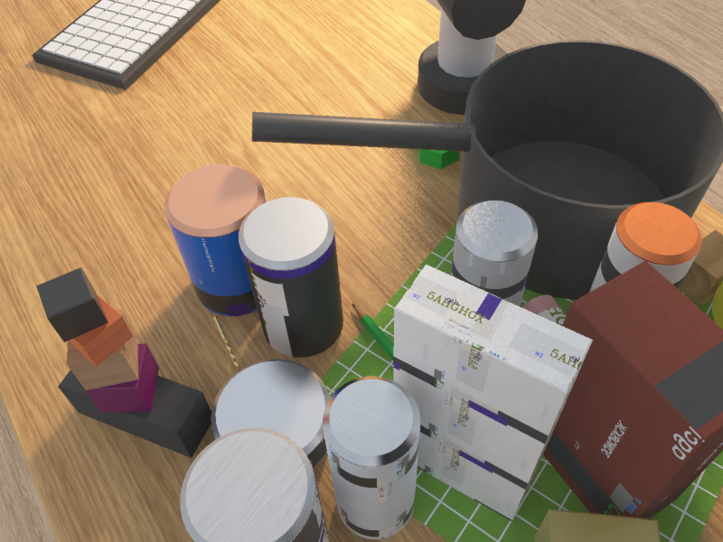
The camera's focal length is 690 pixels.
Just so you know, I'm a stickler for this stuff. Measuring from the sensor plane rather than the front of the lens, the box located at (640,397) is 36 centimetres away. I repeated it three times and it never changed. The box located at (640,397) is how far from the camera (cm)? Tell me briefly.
The box located at (640,397) sits 36 centimetres from the camera.
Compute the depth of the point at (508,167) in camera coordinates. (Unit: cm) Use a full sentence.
Seen from the camera, the point at (508,167) lies at a depth of 67.5 centimetres.
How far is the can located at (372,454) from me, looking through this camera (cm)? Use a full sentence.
The camera sees the can located at (372,454) at a depth of 36.2 centimetres.
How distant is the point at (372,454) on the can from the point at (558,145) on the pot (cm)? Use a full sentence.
The direct distance between the point at (558,145) on the pot and the point at (372,454) on the can works out to 44 centimetres.
